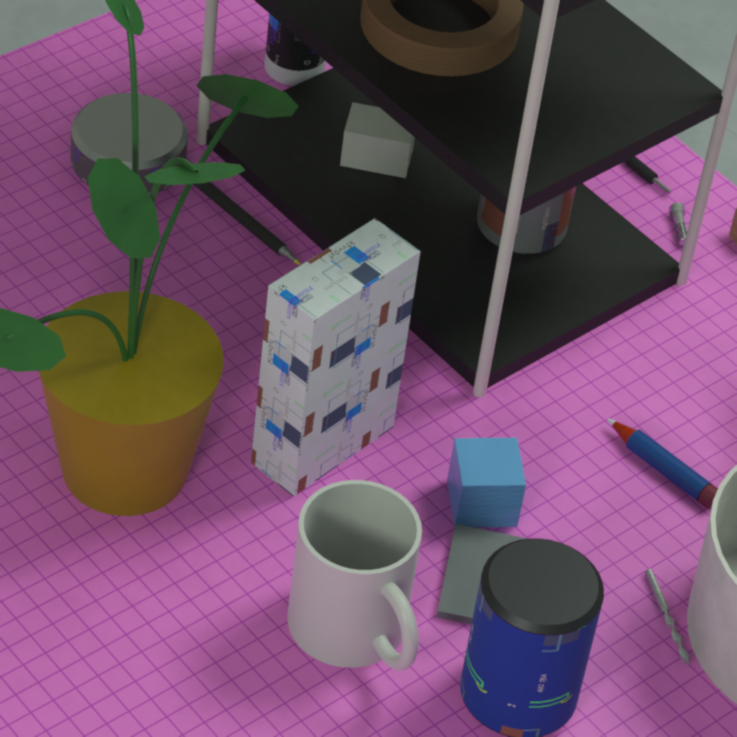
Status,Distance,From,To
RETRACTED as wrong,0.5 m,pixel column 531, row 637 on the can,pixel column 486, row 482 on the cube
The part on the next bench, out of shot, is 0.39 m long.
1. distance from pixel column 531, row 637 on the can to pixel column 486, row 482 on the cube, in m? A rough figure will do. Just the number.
0.2
